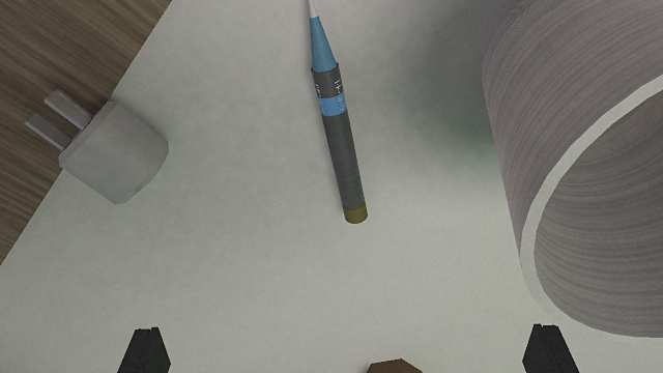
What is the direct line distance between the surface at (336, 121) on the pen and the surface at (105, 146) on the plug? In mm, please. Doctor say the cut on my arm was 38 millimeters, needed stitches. ~81 millimeters
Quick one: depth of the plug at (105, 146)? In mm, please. Depth: 167 millimeters.
